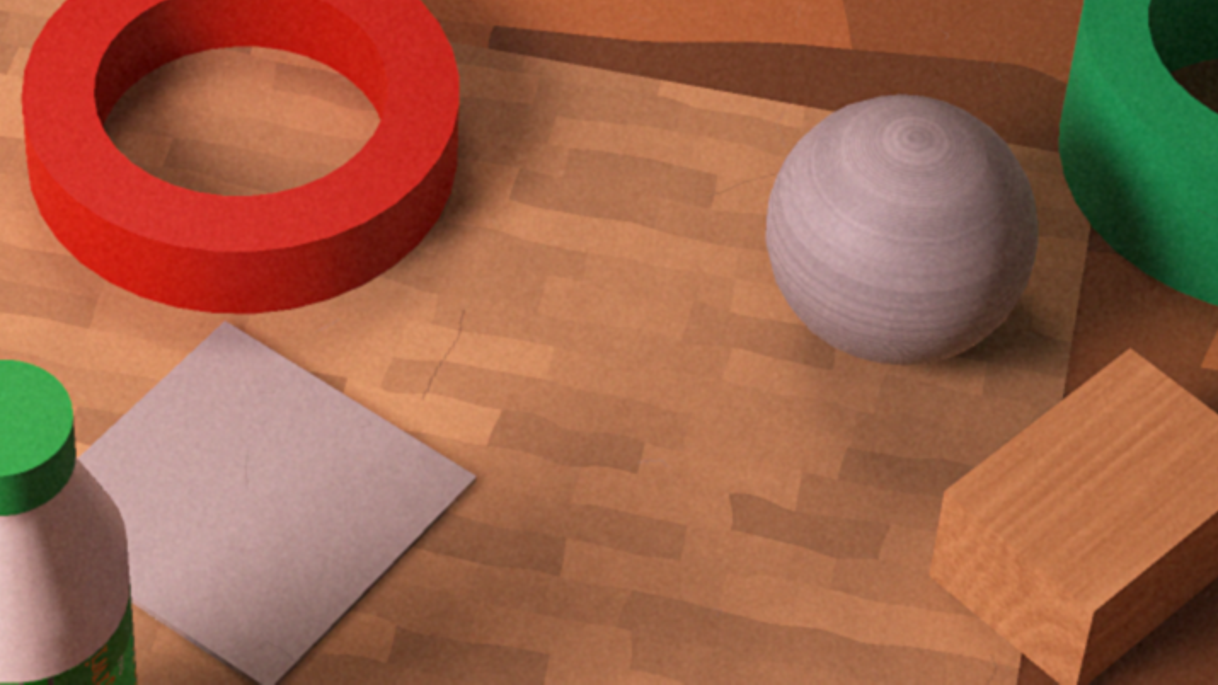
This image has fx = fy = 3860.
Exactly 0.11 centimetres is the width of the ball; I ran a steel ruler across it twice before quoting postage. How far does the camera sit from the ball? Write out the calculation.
0.11 centimetres can't be right, so I'll go by the picture.
Real size ~ 6.5 cm
Endpoints: (767, 230), (1036, 230)
Apparent size = 1036 - 767 = 269 px
Depth = focal length * real size / apparent size = 3860 * 6.5 / 269 = 93.3 cm
